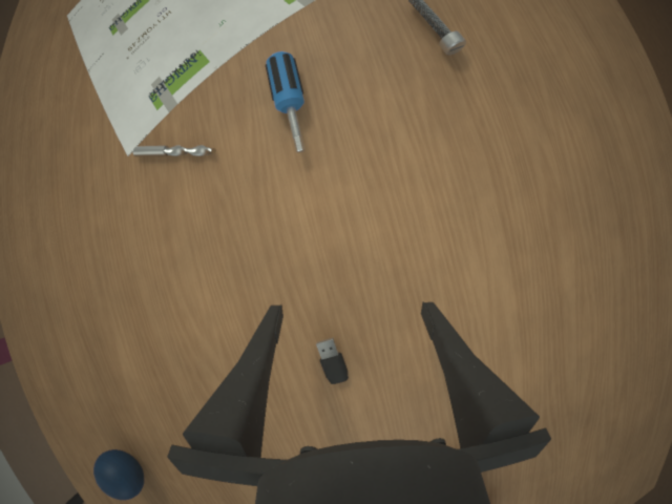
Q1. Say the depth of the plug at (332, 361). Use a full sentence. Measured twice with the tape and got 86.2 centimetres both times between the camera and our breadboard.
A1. Measured from the camera, the plug at (332, 361) is 19.8 centimetres away.

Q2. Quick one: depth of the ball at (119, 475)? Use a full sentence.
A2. The camera sees the ball at (119, 475) at a depth of 18.9 centimetres.

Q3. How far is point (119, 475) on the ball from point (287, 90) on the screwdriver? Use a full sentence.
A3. The 3D distance between point (119, 475) on the ball and point (287, 90) on the screwdriver comes to 36.2 centimetres.

